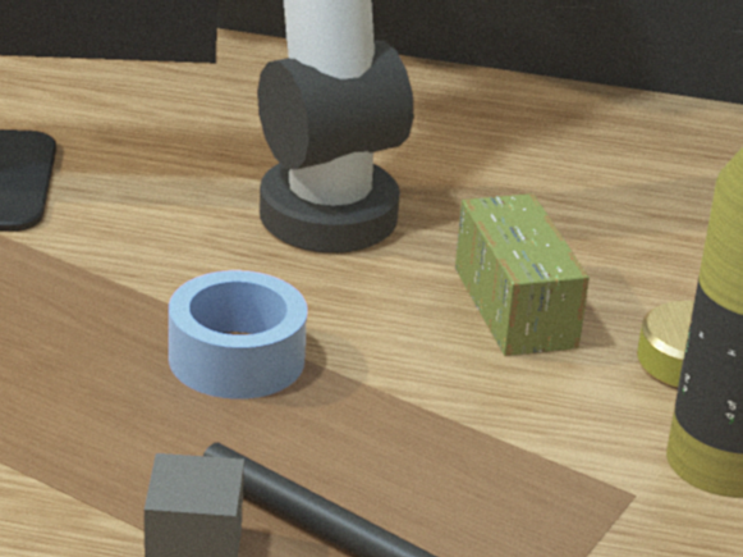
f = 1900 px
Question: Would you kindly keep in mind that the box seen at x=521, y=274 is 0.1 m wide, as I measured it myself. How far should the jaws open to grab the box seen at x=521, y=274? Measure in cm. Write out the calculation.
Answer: Physical size ≈ 10.0 cm (as stated)
There's nothing to calculate: the width is 10.0 cm.
